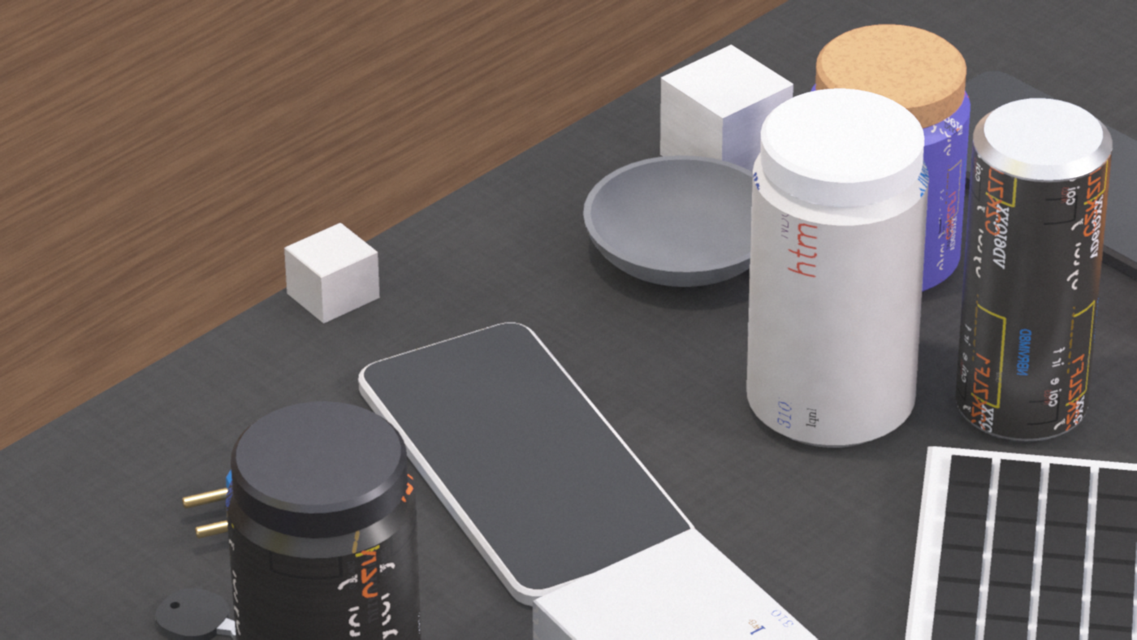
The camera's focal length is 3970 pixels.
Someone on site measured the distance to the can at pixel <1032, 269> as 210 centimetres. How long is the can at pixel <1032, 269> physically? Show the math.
Distance from the camera ~ 210.0 cm (as stated)
Opposite edges: (1017, 441), (1046, 99)
Span in the image = sqrt((1046 - 1017)**2 + (441 - 99)**2) = 343 px
True span = distance from the camera * span in the image / focal length = 210.0 * 343 / 3970 = 18.1 cm
